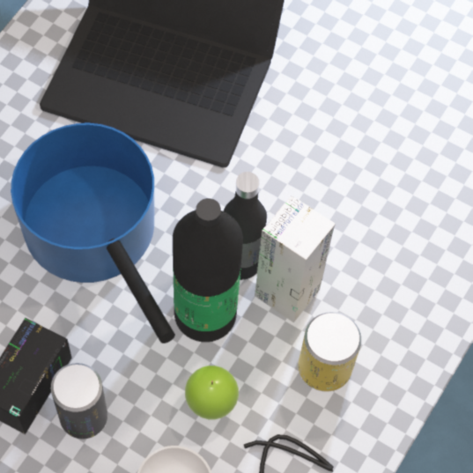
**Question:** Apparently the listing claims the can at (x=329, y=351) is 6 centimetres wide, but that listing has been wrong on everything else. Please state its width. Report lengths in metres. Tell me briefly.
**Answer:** Something like 0.07 m.

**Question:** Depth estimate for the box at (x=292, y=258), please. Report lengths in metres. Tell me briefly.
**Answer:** Its depth is about 1.57 m.

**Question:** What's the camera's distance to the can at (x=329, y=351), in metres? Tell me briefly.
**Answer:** Estimated at 1.59 m.

